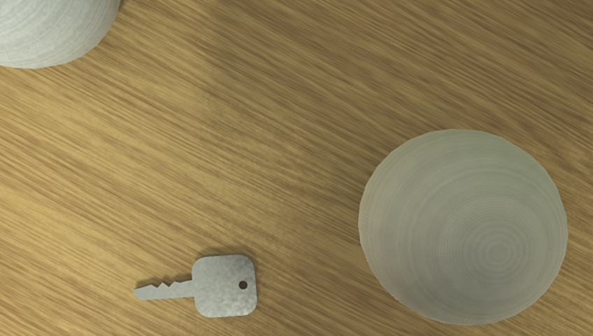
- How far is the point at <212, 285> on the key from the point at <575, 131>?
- That's roughly 16.8 centimetres.
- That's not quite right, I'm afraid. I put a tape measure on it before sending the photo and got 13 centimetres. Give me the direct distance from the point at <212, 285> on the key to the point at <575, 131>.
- Using the given value, 13 centimetres.
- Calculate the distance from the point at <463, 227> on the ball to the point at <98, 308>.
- It comes to 12.4 centimetres.
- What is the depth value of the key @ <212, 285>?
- 13.9 centimetres from the camera.
